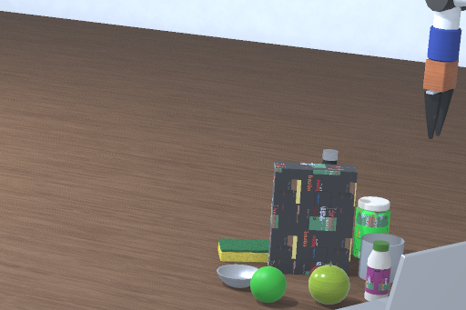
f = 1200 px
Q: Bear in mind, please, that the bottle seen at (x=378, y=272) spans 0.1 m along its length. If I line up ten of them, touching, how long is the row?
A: 1 m
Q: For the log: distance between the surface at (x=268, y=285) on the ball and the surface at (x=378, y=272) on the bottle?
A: 0.19 m
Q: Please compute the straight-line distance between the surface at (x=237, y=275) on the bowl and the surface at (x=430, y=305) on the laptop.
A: 0.47 m
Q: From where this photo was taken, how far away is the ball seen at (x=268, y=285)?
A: 1.94 m
